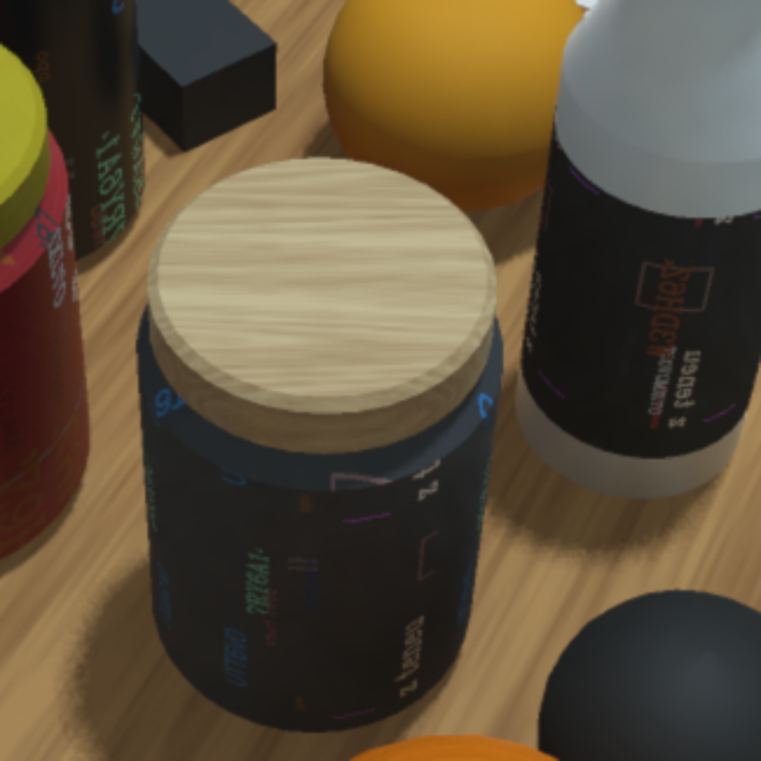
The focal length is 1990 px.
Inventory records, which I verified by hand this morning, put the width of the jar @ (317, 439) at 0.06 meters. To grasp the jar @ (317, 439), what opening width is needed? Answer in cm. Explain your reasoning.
Physical size: about 6.0 cm (from the question)
So the width is 6.0 cm.
